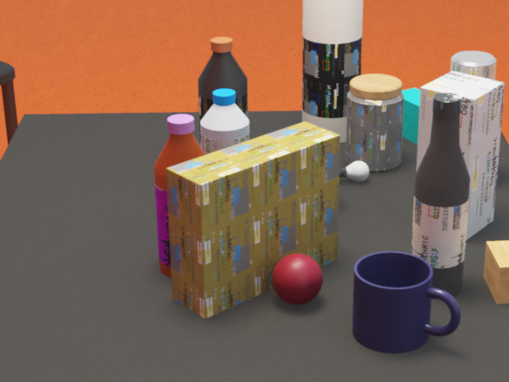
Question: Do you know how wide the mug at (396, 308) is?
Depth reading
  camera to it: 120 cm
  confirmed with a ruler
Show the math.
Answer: Distance from the camera ≈ 120.0 cm (given)
Edges: (353, 302), (456, 302)
Span in pixels = 456 - 353 = 103 px
Focal length ≈ 1130 px
Real span = distance from the camera * span in pixels / focal length = 120.0 * 103 / 1130 = 10.9 cm
